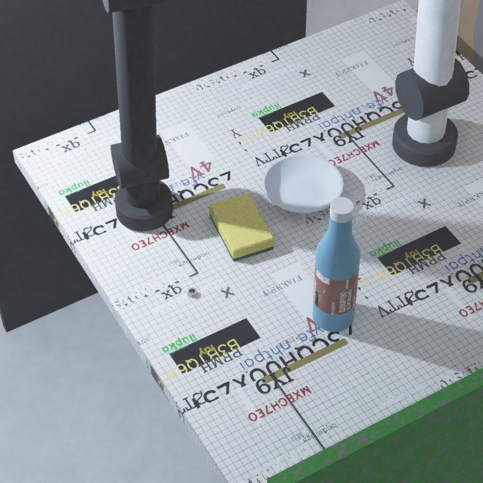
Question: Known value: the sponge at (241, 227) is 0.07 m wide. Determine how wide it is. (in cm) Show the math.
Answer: Physical span ≈ 7.0 cm (your figure)
No estimate is needed, so the answer is 7.0 cm.
